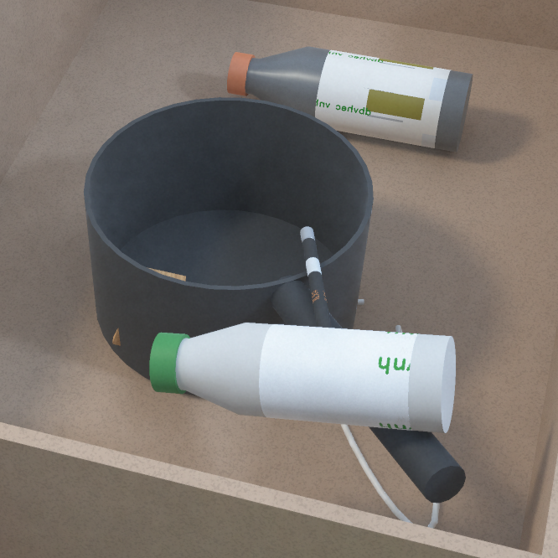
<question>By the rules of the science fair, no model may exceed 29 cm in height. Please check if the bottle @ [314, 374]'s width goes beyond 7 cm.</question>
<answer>no</answer>
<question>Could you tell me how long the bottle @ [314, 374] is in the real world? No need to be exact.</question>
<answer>15 cm</answer>
